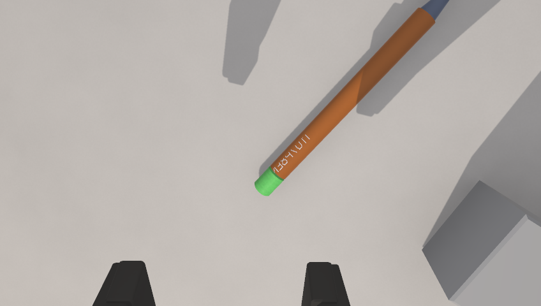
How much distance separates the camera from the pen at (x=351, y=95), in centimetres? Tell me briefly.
Estimated at 16.3 centimeters.
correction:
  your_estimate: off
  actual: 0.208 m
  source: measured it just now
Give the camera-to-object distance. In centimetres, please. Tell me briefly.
That's given as 20.8 centimeters.
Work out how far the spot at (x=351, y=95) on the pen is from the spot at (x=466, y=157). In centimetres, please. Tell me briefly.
Straight line: 7.9 centimeters.
